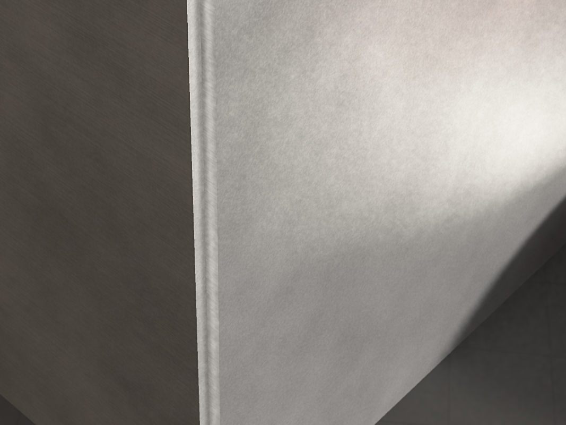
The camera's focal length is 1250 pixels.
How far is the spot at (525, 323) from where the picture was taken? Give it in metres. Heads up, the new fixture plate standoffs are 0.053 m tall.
0.451
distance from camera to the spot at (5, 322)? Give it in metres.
0.385
